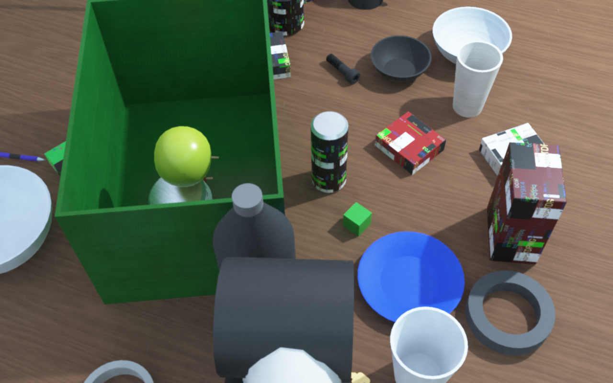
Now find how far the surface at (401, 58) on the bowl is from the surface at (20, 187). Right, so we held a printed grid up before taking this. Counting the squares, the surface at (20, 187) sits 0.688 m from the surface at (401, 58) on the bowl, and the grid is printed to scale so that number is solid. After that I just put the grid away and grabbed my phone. 0.688 m
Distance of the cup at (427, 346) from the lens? about 0.917 m
